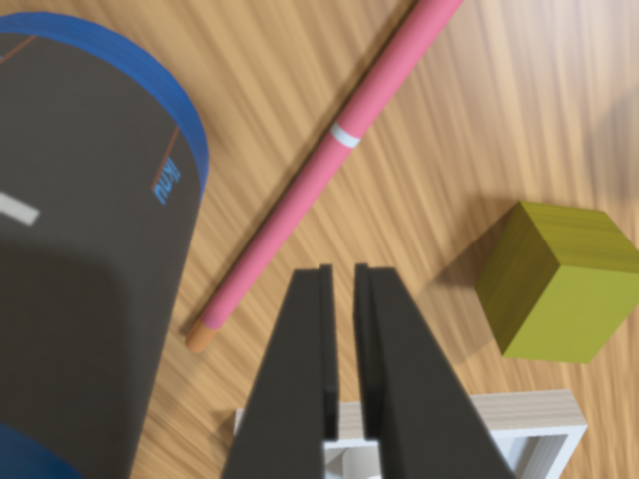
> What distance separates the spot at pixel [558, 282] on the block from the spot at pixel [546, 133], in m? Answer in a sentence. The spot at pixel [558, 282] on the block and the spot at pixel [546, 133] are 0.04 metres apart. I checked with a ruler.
It comes to 0.04 metres.
